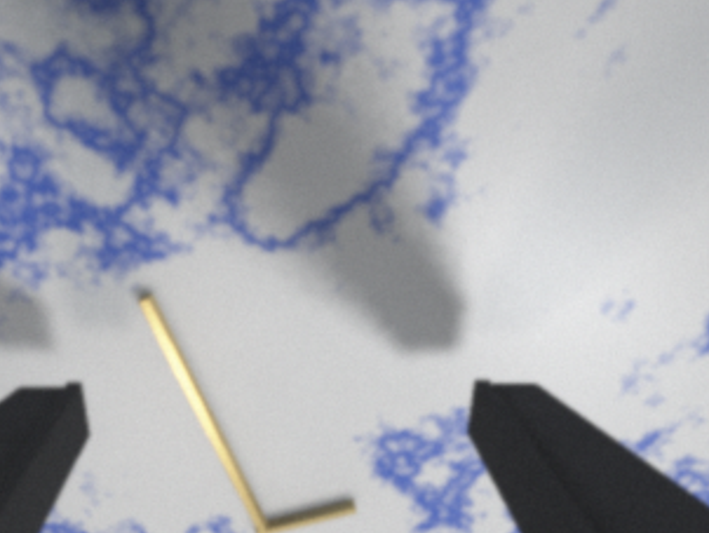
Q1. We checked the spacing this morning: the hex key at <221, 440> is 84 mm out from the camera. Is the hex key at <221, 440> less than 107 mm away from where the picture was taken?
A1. Yep.

